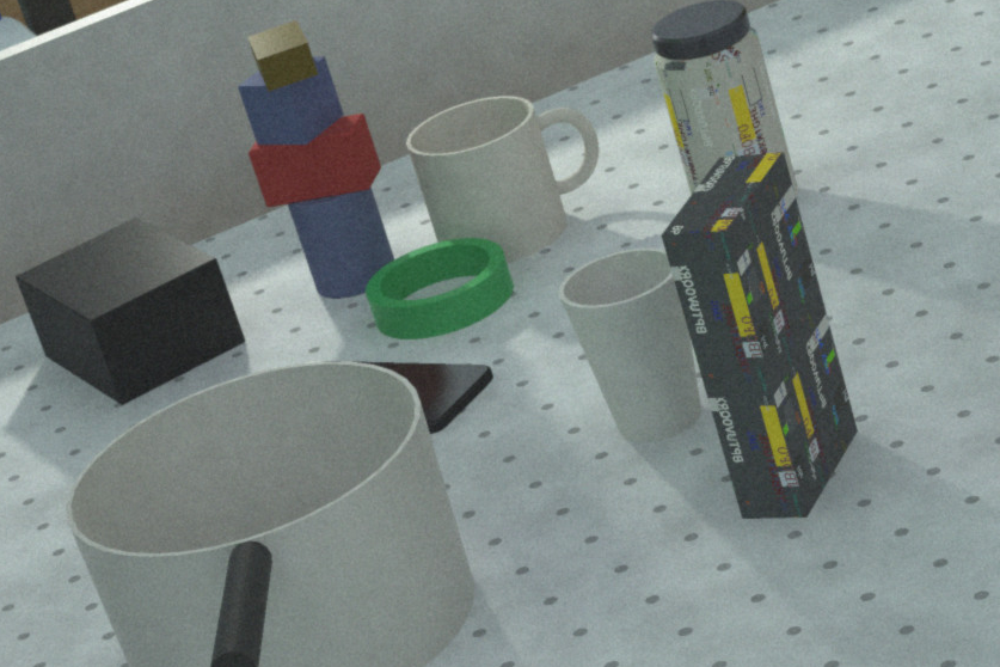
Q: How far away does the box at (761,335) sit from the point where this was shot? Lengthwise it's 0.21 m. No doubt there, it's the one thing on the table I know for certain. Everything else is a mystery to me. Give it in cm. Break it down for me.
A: Real size = 21.0 cm (your figure)
Endpoints: (714, 164), (807, 514)
Apparent size = √((807 - 714)² + (514 - 164)²) = 362 px
Focal length ≈ 3100 px
Depth = focal length · real size / apparent size = 3100 · 21.0 / 362 = 179.8 cm
